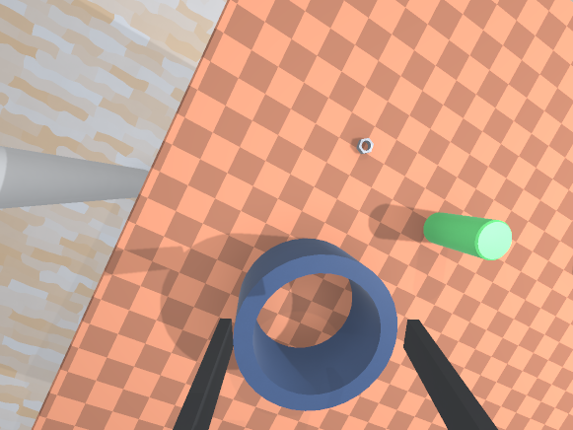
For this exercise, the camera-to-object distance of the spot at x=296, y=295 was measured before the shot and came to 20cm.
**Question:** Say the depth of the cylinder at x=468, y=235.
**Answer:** 16cm.

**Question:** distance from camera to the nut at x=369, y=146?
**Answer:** 19.2cm.

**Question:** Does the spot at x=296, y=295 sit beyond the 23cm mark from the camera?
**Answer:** No.

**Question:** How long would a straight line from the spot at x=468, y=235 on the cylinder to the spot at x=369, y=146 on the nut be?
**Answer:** 8.8cm.

